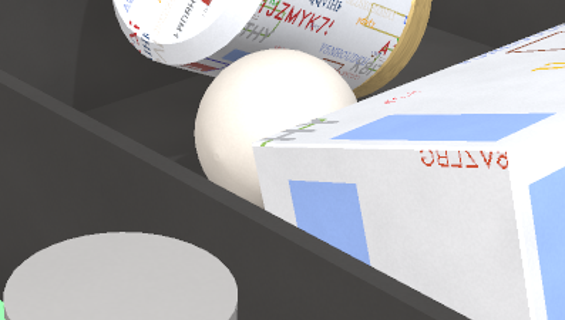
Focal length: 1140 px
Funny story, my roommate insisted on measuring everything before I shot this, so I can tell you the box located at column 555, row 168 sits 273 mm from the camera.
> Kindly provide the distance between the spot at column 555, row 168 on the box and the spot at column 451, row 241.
30 mm
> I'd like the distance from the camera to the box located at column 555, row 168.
273 mm
